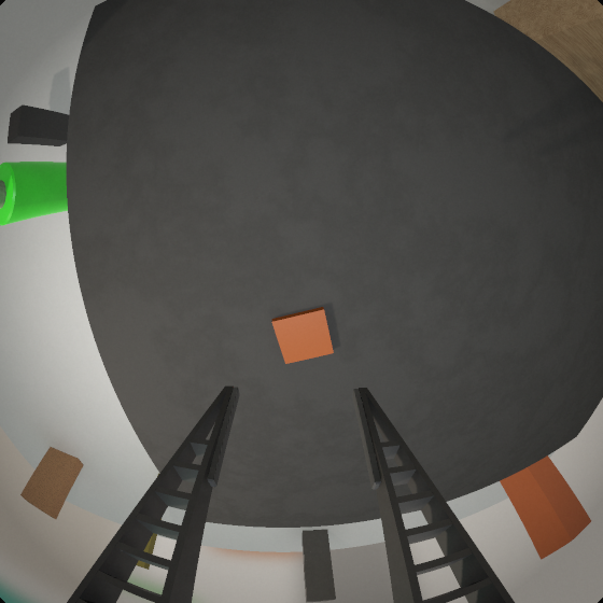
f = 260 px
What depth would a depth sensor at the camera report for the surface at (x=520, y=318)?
293 millimetres

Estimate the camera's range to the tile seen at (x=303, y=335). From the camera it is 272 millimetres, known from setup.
272 millimetres

